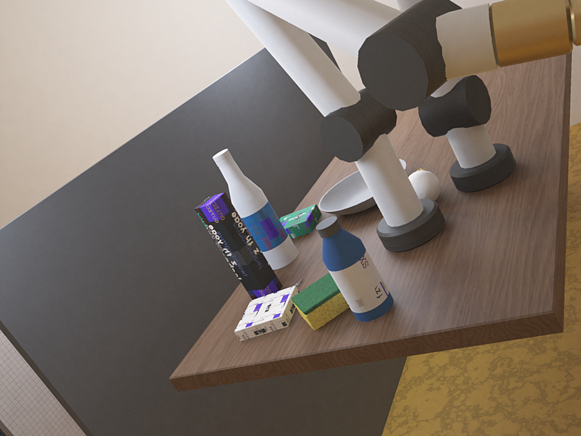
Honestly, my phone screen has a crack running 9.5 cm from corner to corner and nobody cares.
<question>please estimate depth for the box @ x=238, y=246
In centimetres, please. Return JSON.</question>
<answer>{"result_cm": 96.4}</answer>
